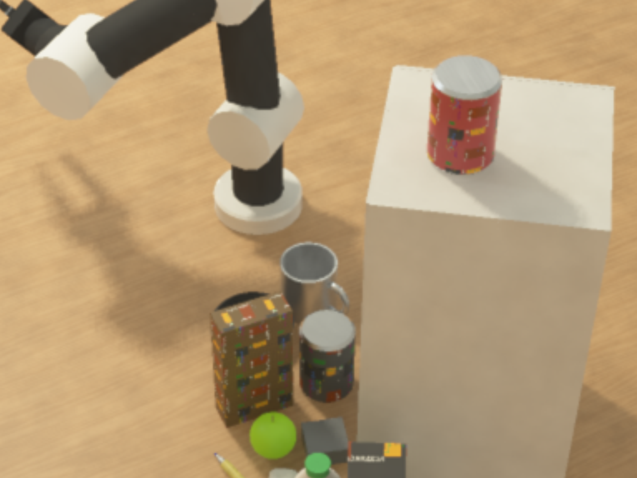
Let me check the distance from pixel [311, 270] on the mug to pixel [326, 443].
0.31 metres.
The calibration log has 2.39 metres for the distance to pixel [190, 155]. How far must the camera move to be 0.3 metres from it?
2.09 metres.
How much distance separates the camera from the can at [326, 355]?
1.95 metres.
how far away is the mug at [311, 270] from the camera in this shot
2.16 metres.
